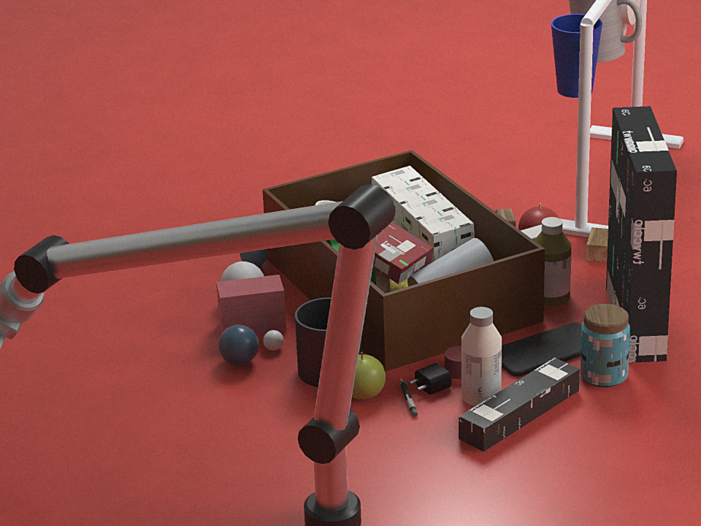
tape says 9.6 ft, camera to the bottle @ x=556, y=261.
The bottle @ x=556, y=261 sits 9.6 ft from the camera.
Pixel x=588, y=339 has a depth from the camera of 8.9 ft.
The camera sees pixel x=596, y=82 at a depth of 12.2 ft.
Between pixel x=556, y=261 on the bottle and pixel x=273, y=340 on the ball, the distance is 1.5 ft.
